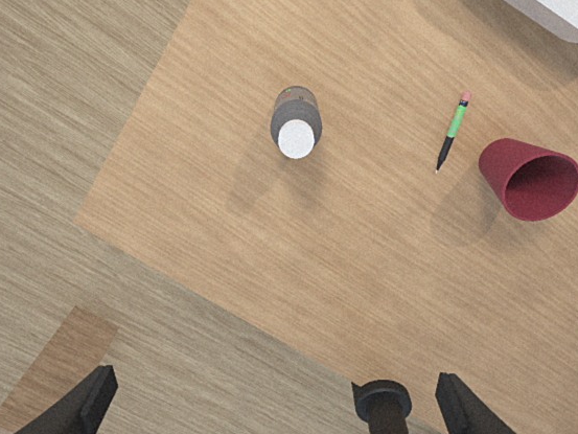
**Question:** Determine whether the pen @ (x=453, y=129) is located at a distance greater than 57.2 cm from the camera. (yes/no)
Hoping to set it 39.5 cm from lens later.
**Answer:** No

